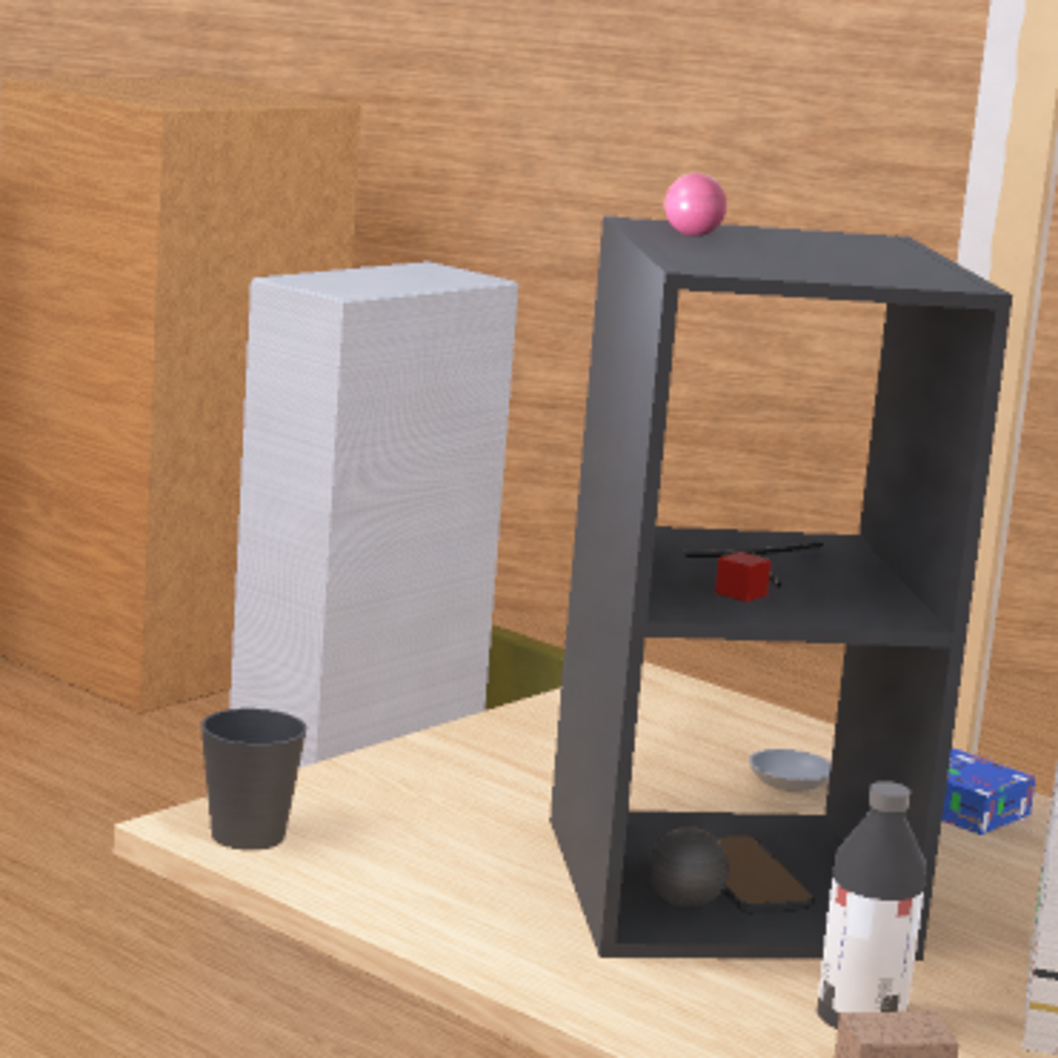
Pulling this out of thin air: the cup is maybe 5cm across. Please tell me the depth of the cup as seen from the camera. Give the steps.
True size ≈ 7.5 cm
Endpoints: (207, 779), (295, 779)
Size in the image = 295 − 207 = 88 px
Focal length ≈ 2440 px
Depth = focal length × true size ÷ size in the image = 2440 × 7.5 ÷ 88 = 208.0 cm
